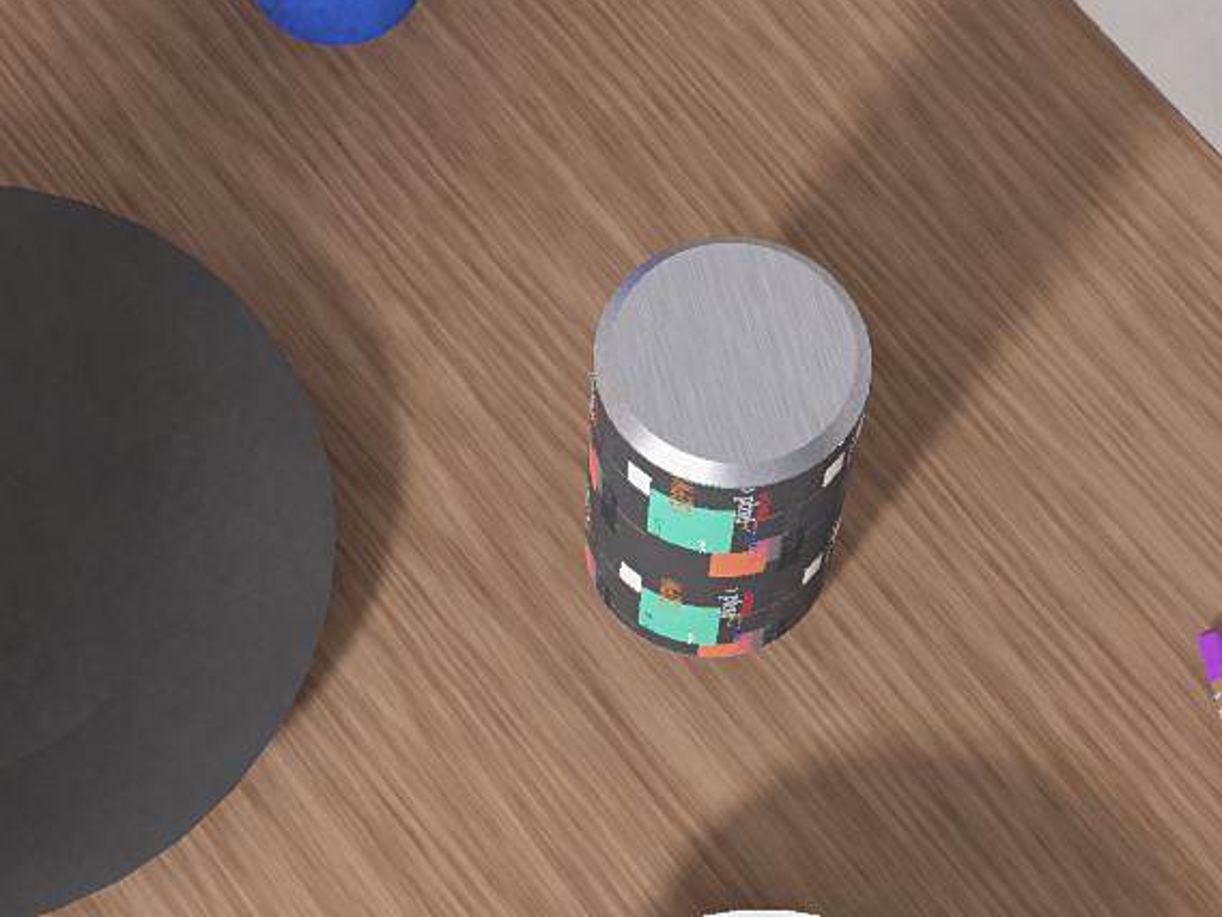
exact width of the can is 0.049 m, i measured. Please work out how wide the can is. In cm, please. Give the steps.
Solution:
Physical span = 4.9 cm (as stated)
Answer: 4.9 cm
